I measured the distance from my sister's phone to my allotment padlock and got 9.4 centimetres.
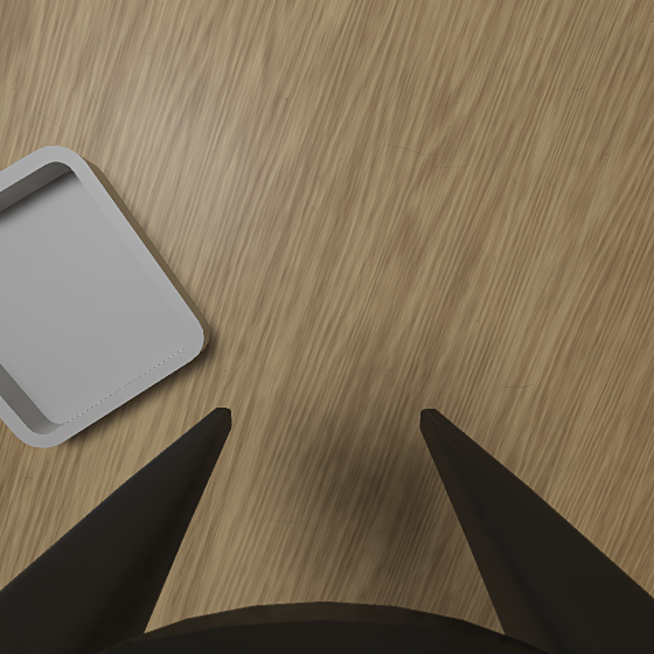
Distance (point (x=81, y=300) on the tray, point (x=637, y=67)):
38.9 centimetres.
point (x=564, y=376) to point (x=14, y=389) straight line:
36.1 centimetres.
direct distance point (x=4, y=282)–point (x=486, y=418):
31.8 centimetres.
